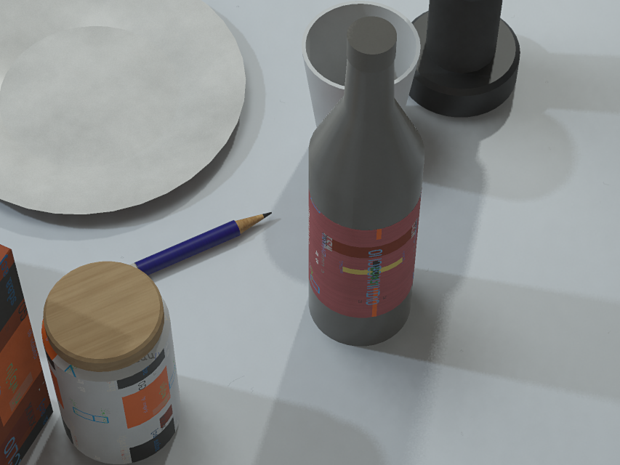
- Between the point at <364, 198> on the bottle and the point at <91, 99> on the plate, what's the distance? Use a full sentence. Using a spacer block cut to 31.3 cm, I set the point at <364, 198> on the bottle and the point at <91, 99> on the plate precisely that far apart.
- The Euclidean distance from the point at <364, 198> on the bottle to the point at <91, 99> on the plate measures 31.3 cm.
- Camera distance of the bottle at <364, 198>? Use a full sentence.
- The depth of the bottle at <364, 198> is 96.4 cm.
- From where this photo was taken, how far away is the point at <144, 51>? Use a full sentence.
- The depth of the point at <144, 51> is 123.1 cm.
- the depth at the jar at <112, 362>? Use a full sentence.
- Measured from the camera, the jar at <112, 362> is 95 cm away.
